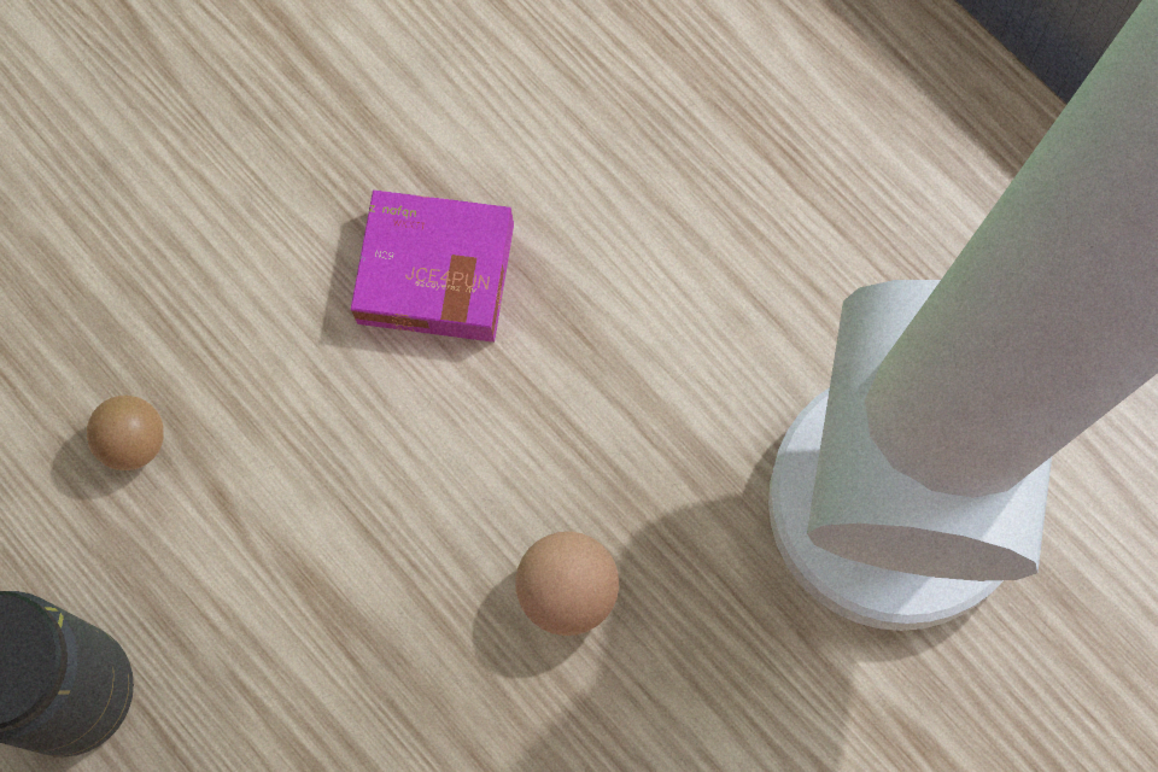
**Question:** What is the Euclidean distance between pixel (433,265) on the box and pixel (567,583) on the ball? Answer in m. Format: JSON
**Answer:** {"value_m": 0.206}

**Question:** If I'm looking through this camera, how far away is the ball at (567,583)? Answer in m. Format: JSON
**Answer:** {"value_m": 1.016}

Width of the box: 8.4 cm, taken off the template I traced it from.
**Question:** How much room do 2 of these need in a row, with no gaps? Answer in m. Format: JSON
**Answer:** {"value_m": 0.168}

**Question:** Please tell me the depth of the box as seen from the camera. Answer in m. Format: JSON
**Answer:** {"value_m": 1.099}

